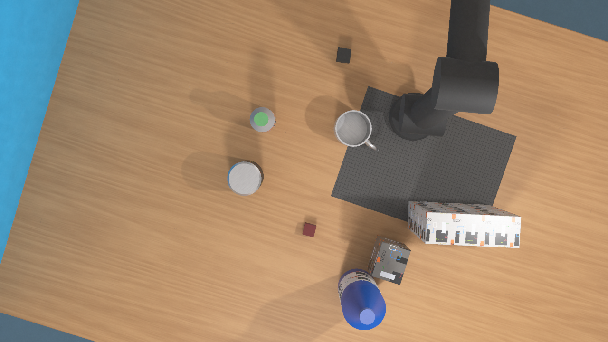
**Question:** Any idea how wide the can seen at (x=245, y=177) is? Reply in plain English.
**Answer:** The can seen at (x=245, y=177) measures 0.08 m across.

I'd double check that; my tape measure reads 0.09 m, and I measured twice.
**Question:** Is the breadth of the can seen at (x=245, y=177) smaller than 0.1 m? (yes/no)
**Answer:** Yes

